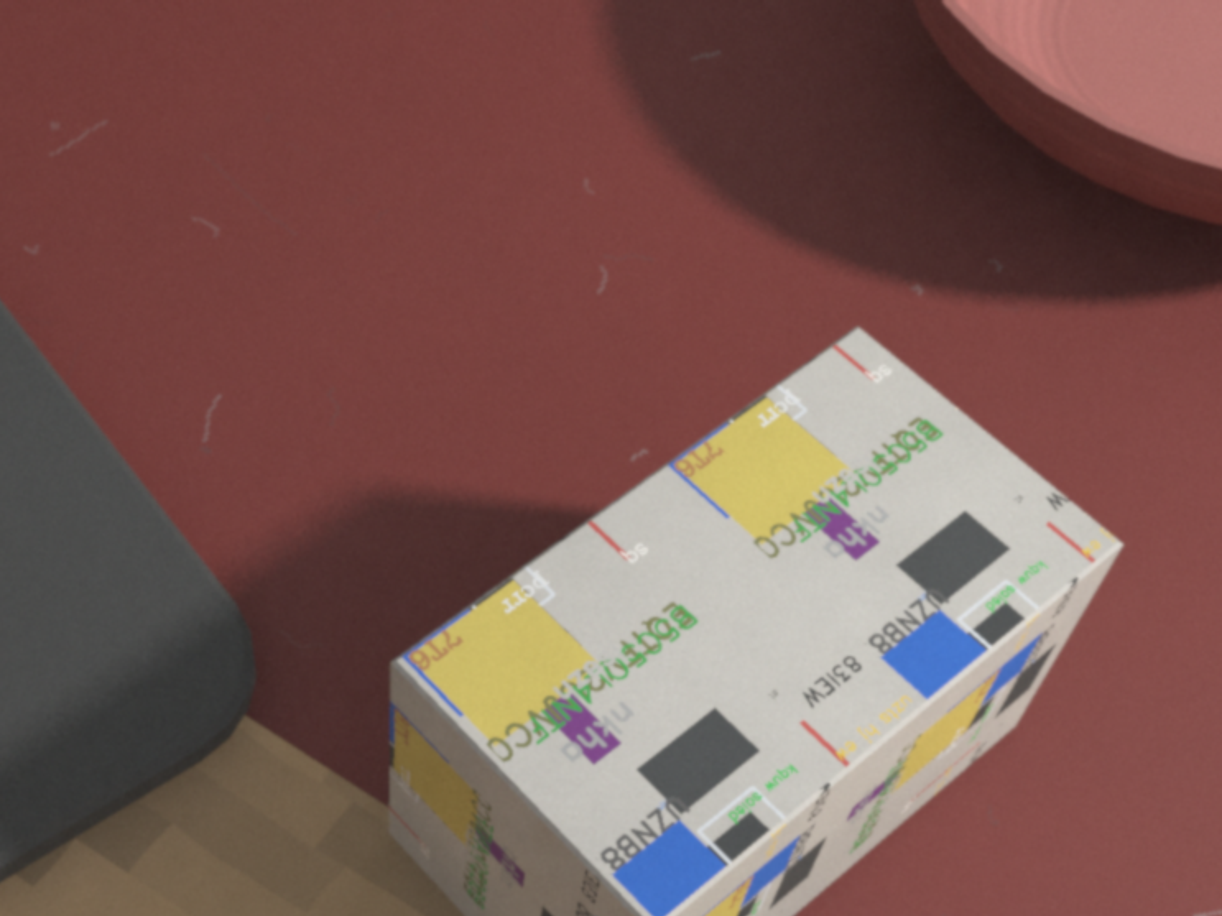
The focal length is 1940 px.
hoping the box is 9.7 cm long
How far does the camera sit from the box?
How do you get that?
Real size: about 13.8 cm
Opposite edges: (456, 905), (997, 442)
Size in pixels = sqrt((997 - 456)^2 + (905 - 442)^2) = 712 px
Distance = focal length * real size / size in pixels = 1940 * 13.8 / 712 = 37.6 cm
